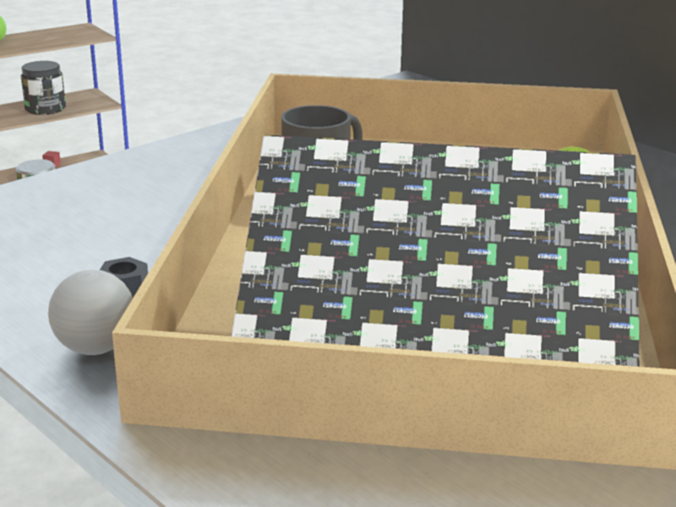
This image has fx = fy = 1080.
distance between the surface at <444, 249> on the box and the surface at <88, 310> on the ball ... 27 centimetres
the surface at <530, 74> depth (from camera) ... 138 centimetres
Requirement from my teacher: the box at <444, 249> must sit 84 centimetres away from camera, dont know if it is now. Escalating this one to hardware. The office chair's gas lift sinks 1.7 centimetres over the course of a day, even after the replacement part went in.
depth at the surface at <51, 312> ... 83 centimetres
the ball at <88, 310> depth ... 82 centimetres
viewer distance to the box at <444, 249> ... 80 centimetres
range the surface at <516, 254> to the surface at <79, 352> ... 34 centimetres
